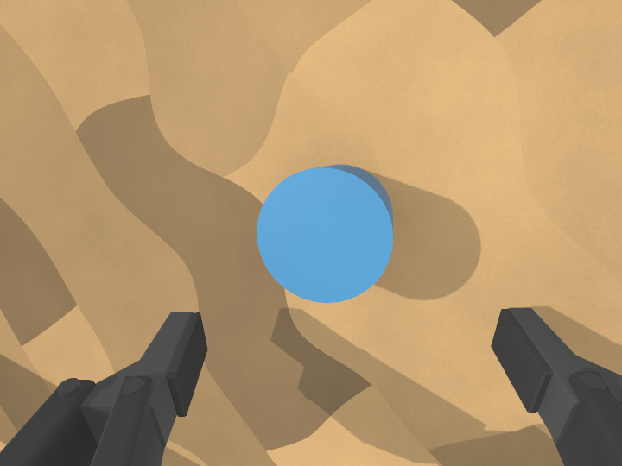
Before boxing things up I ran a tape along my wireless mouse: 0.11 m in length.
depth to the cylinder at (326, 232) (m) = 0.098
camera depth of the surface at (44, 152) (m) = 0.151
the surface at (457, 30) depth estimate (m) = 0.113
